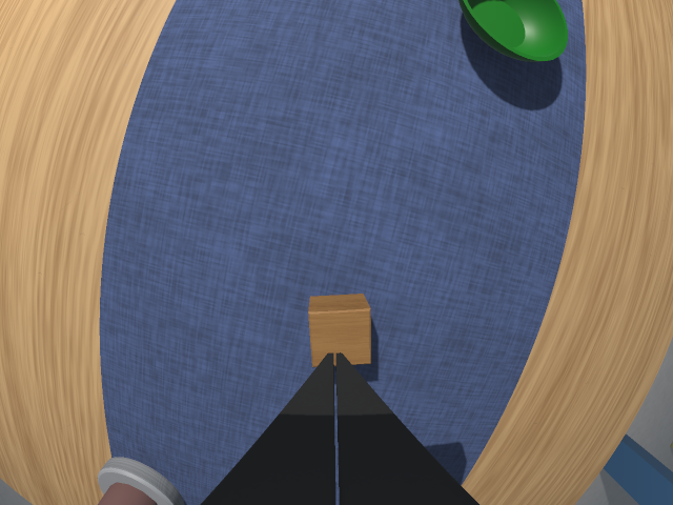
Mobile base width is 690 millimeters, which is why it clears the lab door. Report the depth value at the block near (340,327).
About 166 millimeters.

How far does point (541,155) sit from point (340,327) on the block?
Roughly 183 millimeters in a straight line.

